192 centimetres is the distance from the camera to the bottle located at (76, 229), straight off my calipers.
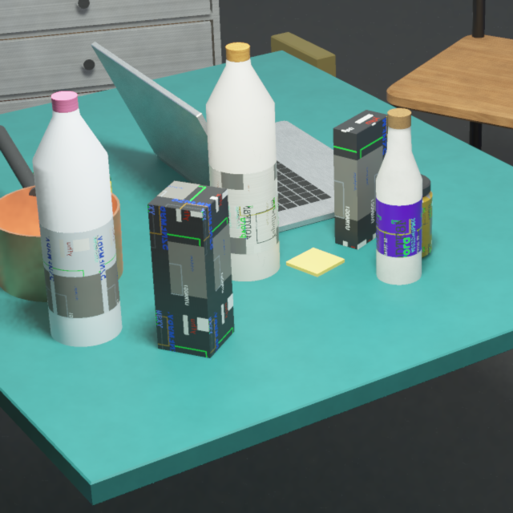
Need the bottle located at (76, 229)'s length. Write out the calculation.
Distance = 192.0 cm (as stated)
Edges: (62, 91), (89, 345)
Size in pixels = √((89 - 62)² + (345 - 91)²) = 255 px
Focal length ≈ 1610 px
Actual size = distance · size in pixels / focal length = 192.0 · 255 / 1610 = 30.4 cm
